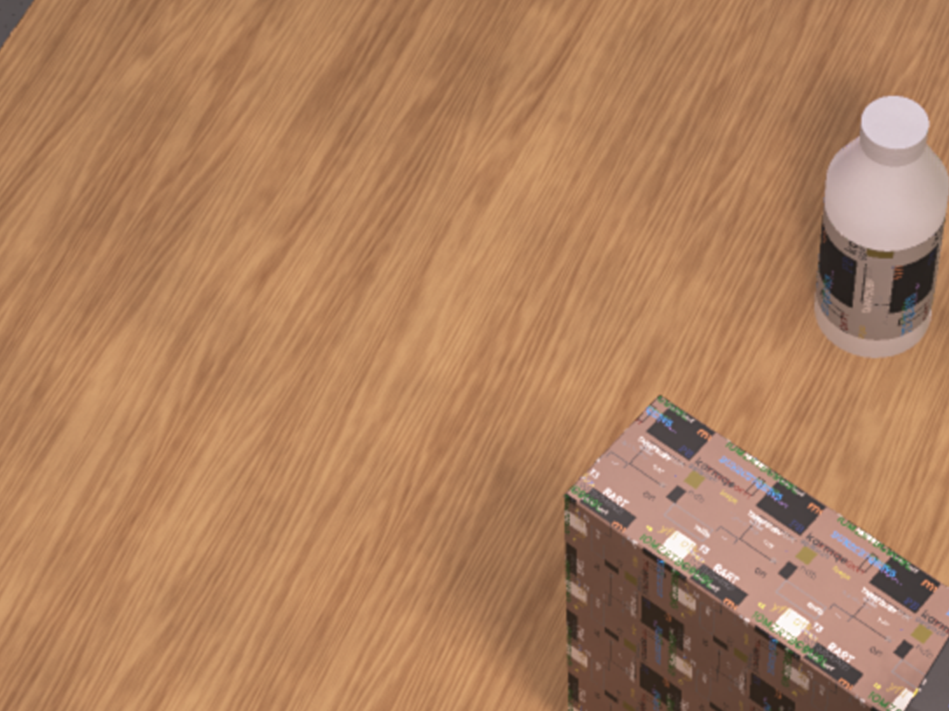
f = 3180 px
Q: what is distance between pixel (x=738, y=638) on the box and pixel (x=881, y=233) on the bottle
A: The 3D distance between pixel (x=738, y=638) on the box and pixel (x=881, y=233) on the bottle comes to 0.28 m.
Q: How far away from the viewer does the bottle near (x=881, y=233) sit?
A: Seen from the camera, the bottle near (x=881, y=233) lies at a depth of 1.44 m.
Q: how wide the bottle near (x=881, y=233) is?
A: The physical width of the bottle near (x=881, y=233) comes out to 0.05 m.
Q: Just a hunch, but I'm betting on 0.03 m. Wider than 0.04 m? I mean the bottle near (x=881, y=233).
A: yes
